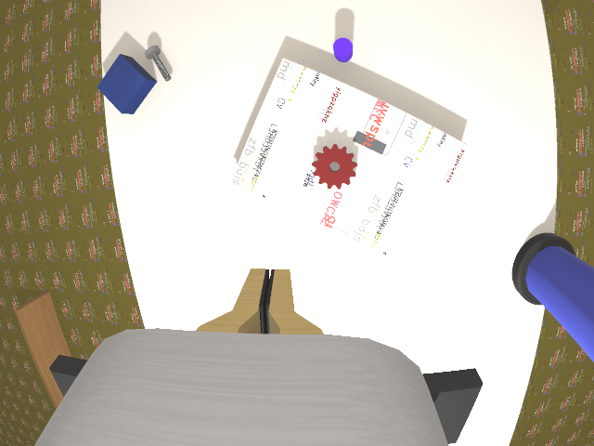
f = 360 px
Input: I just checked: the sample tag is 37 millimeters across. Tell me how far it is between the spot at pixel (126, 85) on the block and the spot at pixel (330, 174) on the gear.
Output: 261 millimeters
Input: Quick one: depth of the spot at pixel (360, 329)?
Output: 433 millimeters
